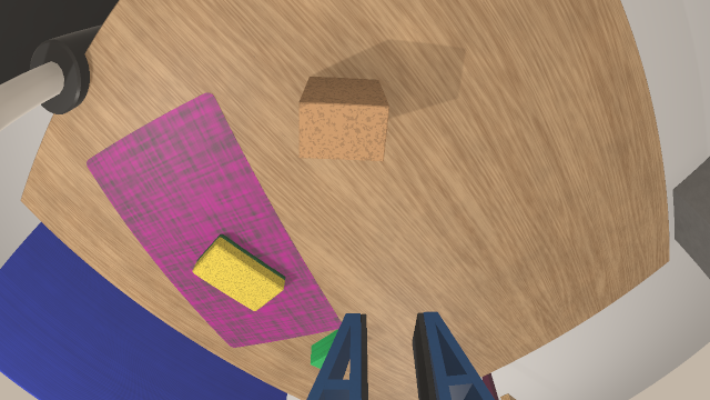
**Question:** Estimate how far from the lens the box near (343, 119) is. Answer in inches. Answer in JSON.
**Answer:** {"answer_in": 10}

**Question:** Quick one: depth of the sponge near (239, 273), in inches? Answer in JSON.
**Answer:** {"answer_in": 16.6}

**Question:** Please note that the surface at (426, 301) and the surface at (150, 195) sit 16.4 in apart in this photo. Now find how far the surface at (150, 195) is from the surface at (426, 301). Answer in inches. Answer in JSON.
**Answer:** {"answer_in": 16.4}

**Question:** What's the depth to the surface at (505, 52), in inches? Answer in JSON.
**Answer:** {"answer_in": 12.5}

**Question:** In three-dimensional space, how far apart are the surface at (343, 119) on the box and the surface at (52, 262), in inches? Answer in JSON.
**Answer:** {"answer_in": 32.7}

